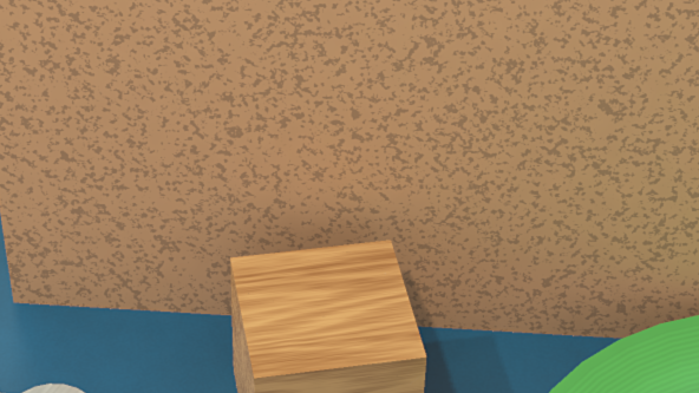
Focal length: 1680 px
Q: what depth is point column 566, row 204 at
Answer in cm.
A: 46.1 centimetres.
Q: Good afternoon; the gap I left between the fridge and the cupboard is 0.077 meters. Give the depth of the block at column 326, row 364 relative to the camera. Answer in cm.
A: 42.4 centimetres.
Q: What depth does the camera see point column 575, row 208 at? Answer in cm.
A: 46.2 centimetres.
